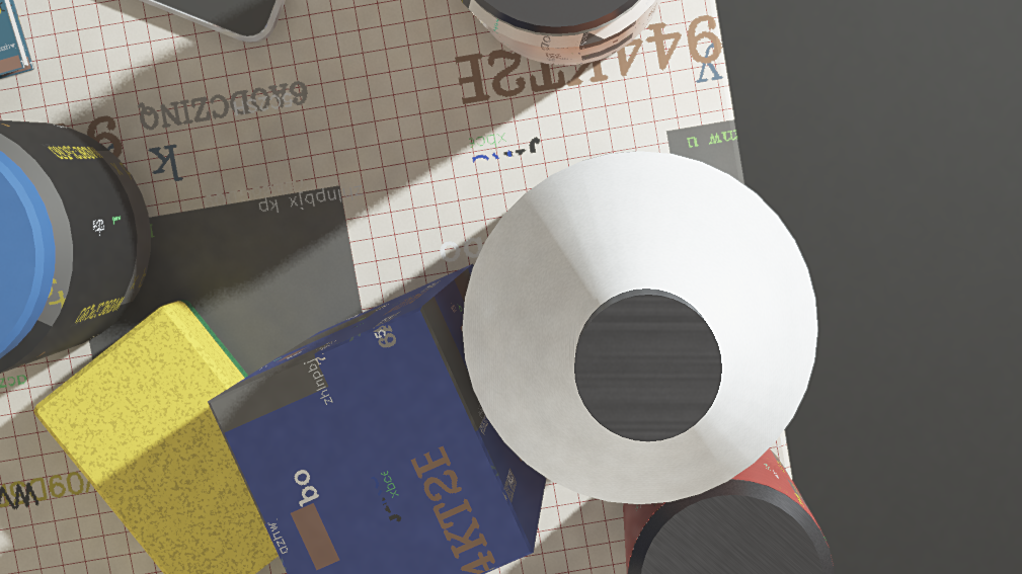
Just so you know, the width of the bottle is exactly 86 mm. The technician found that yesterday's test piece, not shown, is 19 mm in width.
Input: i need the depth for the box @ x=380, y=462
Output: 472 mm
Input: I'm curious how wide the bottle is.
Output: 86 mm
